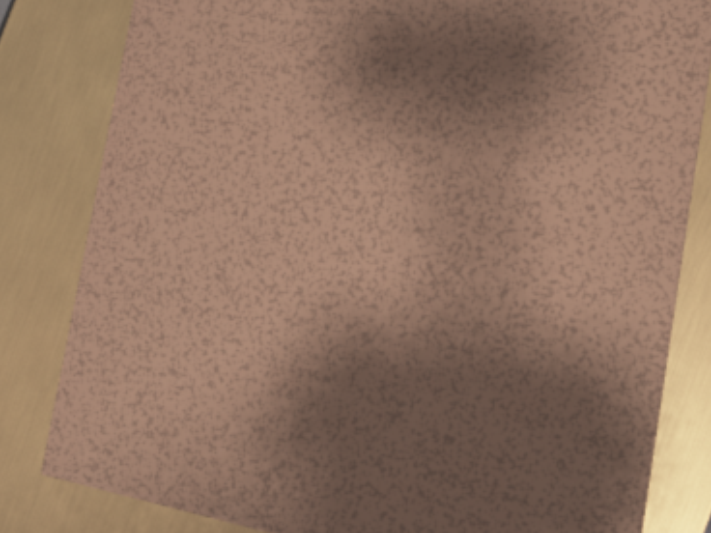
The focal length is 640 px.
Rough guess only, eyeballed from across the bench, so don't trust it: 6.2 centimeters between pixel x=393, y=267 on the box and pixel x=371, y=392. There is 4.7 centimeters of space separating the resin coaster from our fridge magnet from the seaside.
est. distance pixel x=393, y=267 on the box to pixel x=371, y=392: 4.2 centimeters
